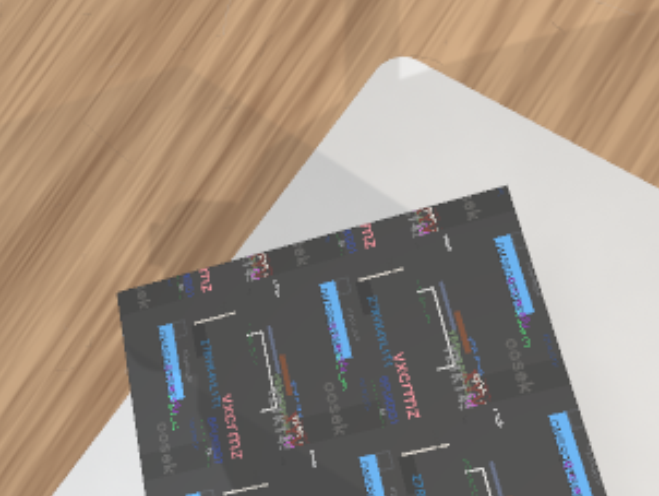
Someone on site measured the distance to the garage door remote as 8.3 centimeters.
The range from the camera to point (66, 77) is 43 centimeters.
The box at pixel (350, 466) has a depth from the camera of 24.2 centimeters.
